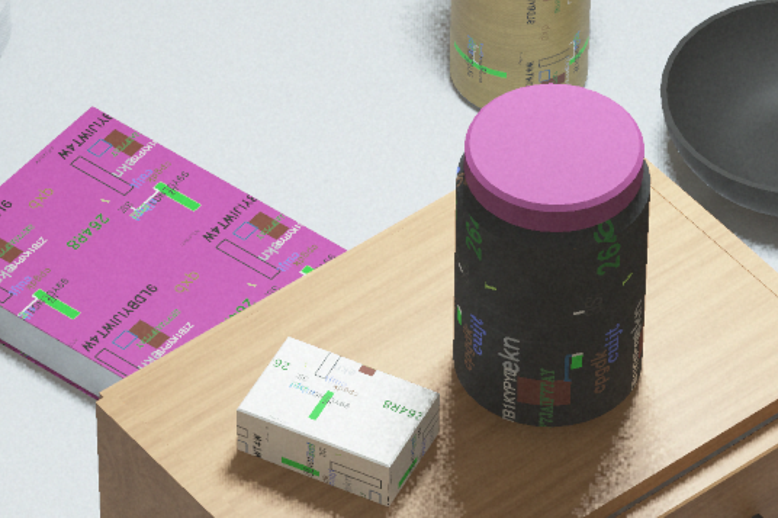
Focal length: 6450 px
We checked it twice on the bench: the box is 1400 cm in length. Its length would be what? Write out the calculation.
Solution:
1400 cm can't be right, so I'll go by the picture.
Distance from the camera ≈ 252.1 cm
Endpoints: (253, 388), (424, 453)
Size in the image = √((424 − 253)² + (453 − 388)²) = 183 px
Actual size = distance from the camera × size in the image ÷ focal length = 252.1 × 183 ÷ 6450 = 7.2 cm
